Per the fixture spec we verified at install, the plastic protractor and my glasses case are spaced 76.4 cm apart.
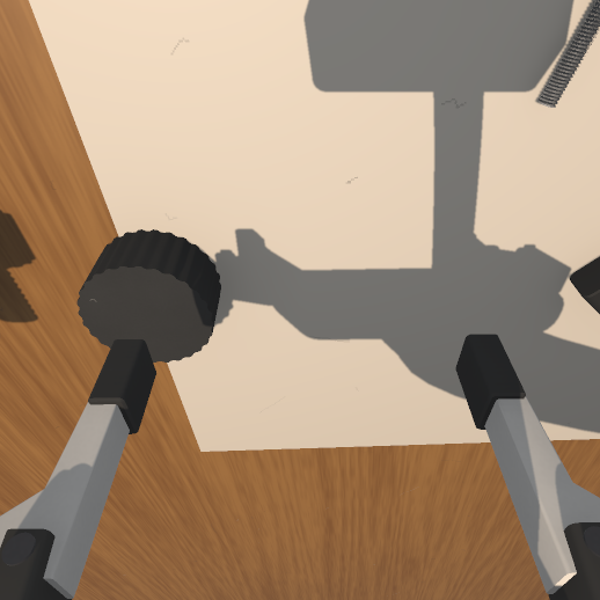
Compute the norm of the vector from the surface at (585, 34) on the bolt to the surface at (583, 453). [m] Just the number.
0.271
